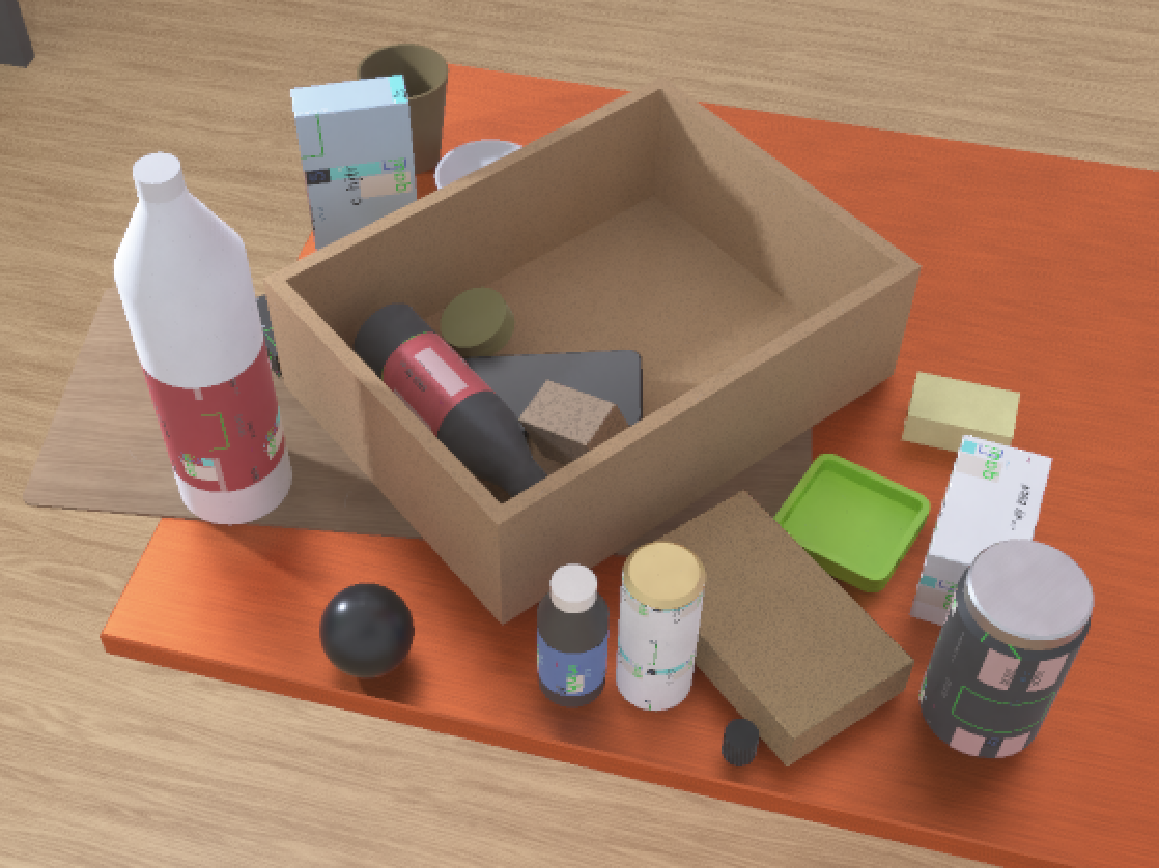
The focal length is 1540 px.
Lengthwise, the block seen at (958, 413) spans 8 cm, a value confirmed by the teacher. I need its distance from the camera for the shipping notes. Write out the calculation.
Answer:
Real span ≈ 8.0 cm (your figure)
Edge pixels: (908, 405), (1011, 427)
Span in the image = sqrt((1011 - 908)^2 + (427 - 405)^2) = 105 px
Depth = focal length * real span / span in the image = 1540 * 8.0 / 105 = 117.3 cm
